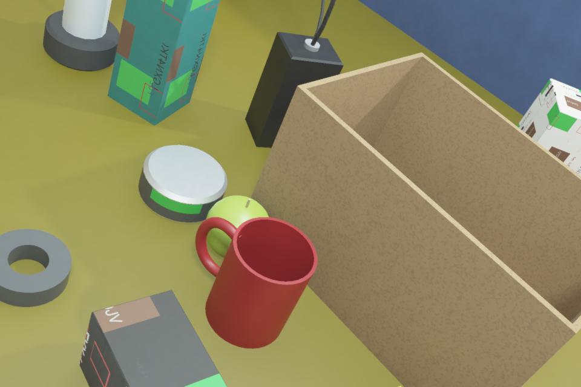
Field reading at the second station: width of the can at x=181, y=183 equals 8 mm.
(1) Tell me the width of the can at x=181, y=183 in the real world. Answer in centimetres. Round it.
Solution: I think there's been a mix-up: it looks like 8 centimetres, not 8 mm.
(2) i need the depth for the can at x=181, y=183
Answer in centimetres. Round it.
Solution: 66 centimetres
